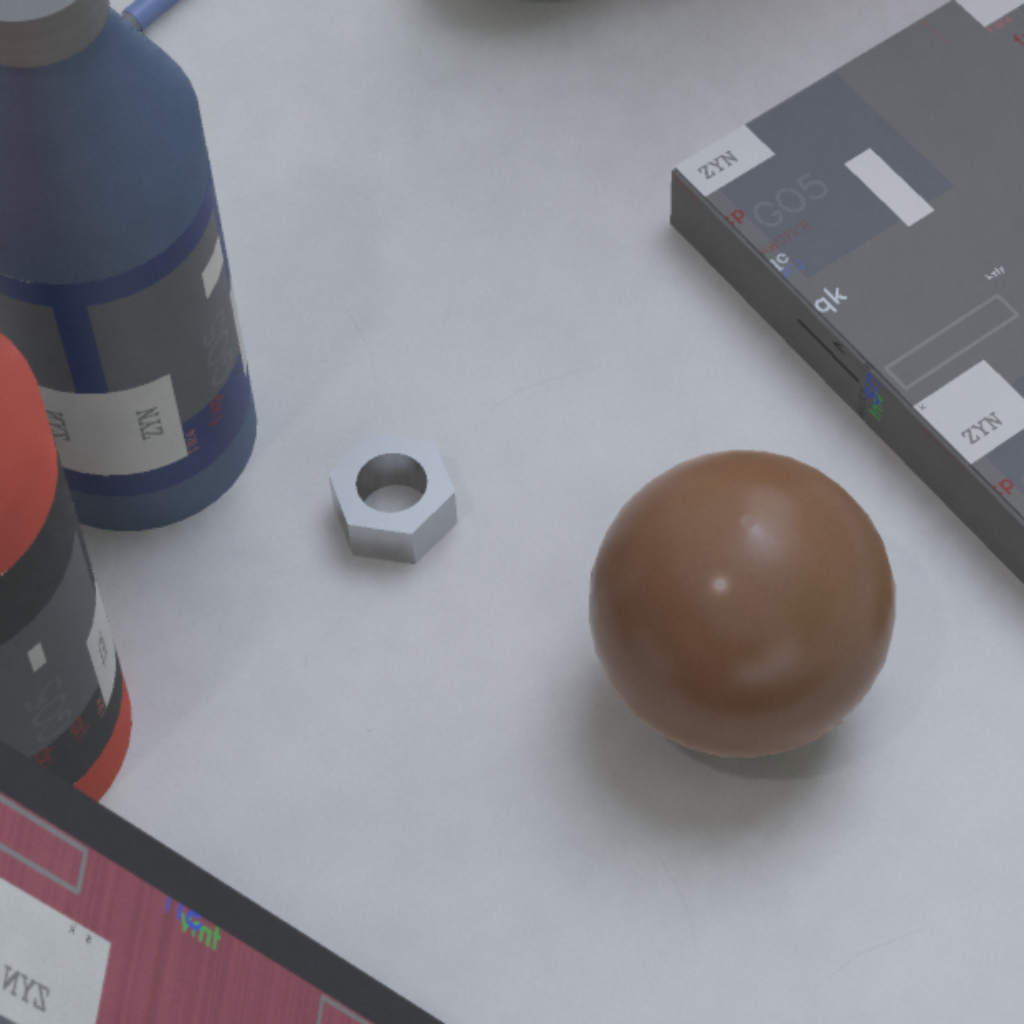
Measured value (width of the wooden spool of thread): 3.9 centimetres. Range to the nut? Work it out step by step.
Real size ≈ 2.6 cm
Edges: (340, 518), (447, 478)
Size in pixels = √((447 − 340)² + (518 − 478)²) = 114 px
Focal length ≈ 2900 px
Depth = focal length × real size / size in pixels = 2900 × 2.6 / 114 = 66.1 cm
